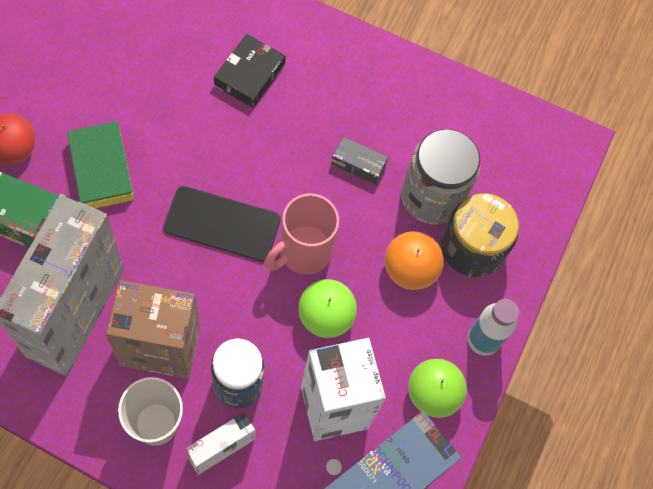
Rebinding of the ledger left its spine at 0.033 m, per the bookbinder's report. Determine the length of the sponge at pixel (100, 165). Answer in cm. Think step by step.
Distance from the camera ≈ 147.3 cm
Endpoints: (91, 126), (108, 204)
Span in the image = √((108 - 91)² + (204 - 126)²) = 80 px
Focal length ≈ 1060 px
Real span = distance from the camera · span in the image / focal length = 147.3 · 80 / 1060 = 11.1 cm
